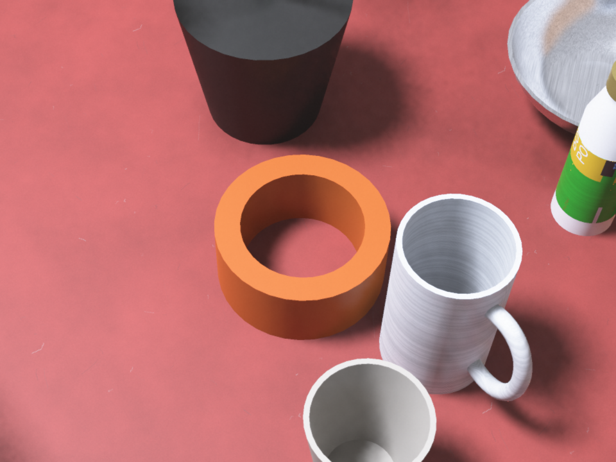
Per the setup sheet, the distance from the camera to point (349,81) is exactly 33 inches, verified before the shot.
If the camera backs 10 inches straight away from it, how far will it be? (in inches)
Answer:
43
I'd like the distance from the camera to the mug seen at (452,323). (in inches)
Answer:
24.1
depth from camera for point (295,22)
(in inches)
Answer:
28.3
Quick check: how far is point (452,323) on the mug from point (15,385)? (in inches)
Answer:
11.2
